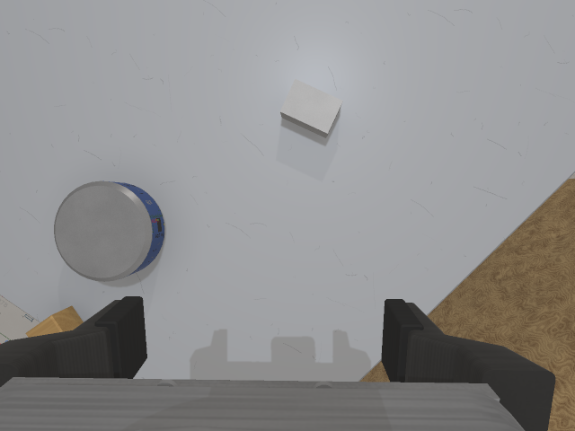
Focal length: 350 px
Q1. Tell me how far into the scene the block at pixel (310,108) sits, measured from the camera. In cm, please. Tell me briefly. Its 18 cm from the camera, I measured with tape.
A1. The camera sees the block at pixel (310,108) at a depth of 18 cm.

